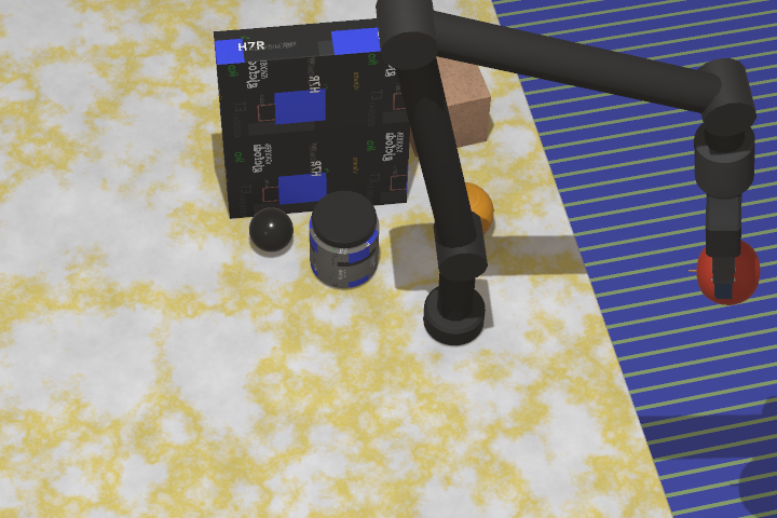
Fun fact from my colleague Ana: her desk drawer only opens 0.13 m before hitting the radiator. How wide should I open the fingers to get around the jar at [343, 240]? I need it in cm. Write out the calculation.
Depth ≈ 232.6 cm
Edges: (310, 239), (378, 239)
Span in pixels = 378 − 310 = 68 px
Focal length ≈ 1880 px
True span = depth × span in pixels / focal length = 232.6 × 68 / 1880 = 8.4 cm
